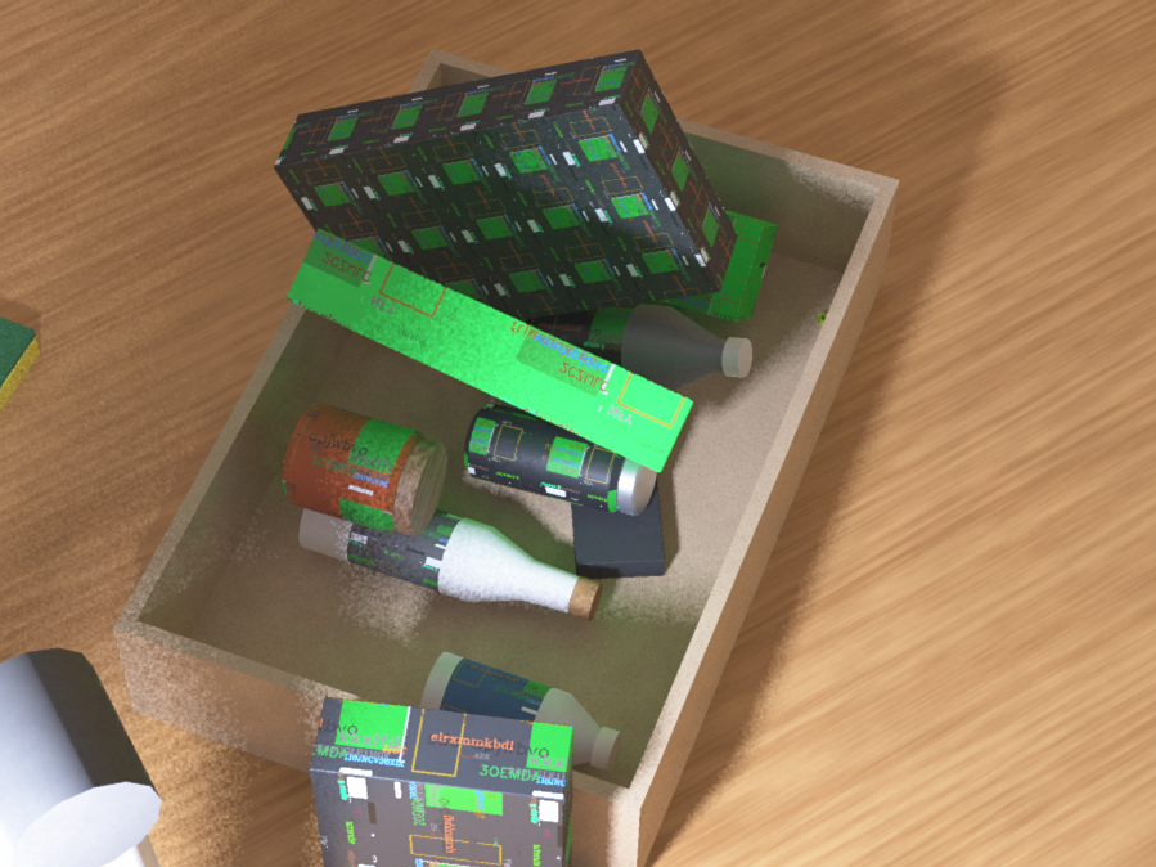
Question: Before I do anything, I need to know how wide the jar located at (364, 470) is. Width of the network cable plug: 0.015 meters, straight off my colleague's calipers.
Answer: around 0.08 meters

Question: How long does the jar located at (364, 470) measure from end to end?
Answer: around 0.12 meters

